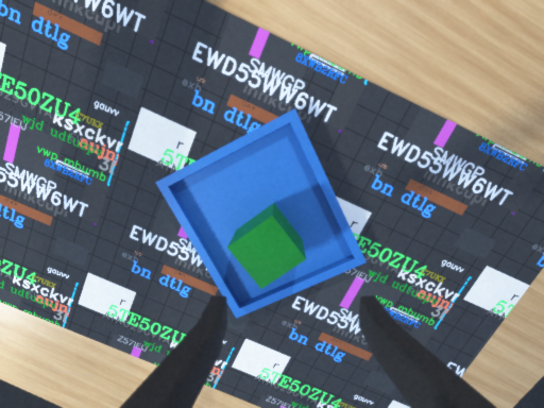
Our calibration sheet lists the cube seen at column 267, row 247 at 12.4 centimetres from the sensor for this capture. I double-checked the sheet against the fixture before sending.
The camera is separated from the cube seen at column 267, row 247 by 12.4 centimetres.
